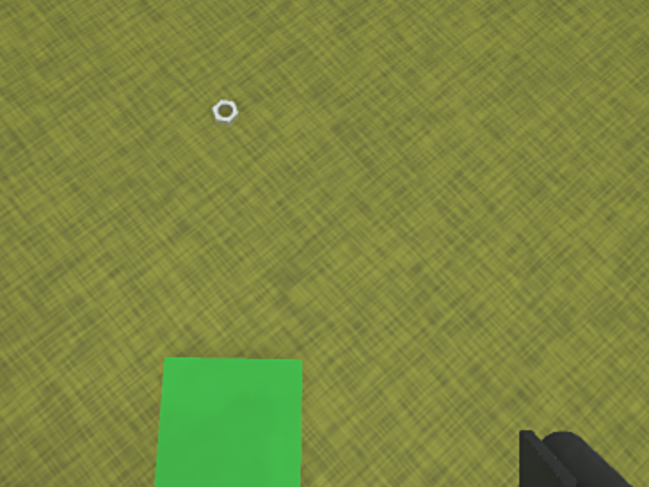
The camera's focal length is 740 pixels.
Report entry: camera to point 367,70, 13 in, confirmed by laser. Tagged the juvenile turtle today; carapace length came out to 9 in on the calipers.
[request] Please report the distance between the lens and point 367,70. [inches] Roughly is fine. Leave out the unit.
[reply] 13
